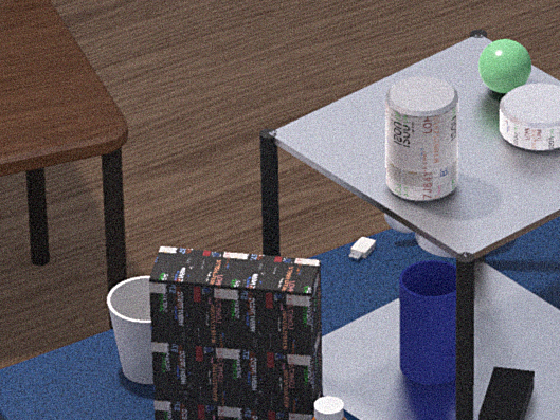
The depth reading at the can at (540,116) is 16 ft.
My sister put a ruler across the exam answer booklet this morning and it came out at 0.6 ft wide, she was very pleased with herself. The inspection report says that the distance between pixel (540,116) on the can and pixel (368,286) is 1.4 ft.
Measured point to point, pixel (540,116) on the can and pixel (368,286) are 1.4 ft apart.
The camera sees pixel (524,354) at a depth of 16.9 ft.
